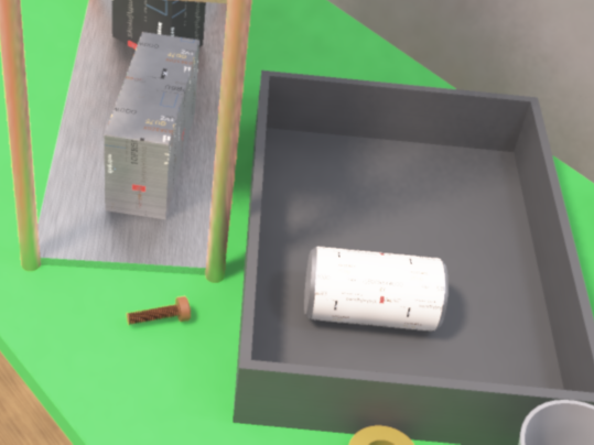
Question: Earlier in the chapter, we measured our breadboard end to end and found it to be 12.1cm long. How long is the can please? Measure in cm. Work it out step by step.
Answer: Distance ≈ 91.0 cm
Edge pixels: (305, 282), (447, 295)
Apparent size = √((447 − 305)² + (295 − 282)²) = 143 px
Focal length ≈ 1030 px
Physical size = distance × apparent size / focal length = 91.0 × 143 / 1030 = 12.6 cm
